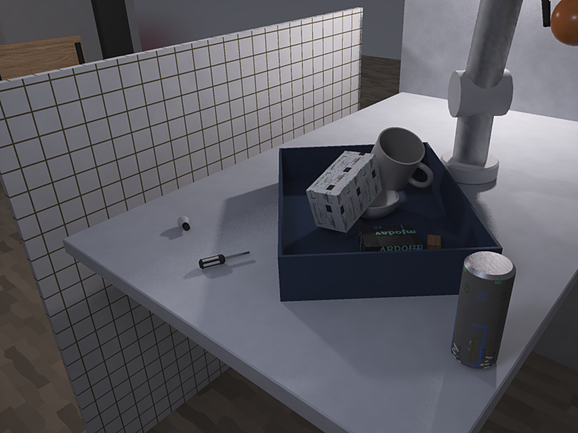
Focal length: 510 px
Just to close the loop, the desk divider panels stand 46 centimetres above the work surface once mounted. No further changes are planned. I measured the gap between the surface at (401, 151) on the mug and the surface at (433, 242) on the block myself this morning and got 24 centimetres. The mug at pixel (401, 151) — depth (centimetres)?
106 cm.
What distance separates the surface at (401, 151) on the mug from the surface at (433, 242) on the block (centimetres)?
24 cm.
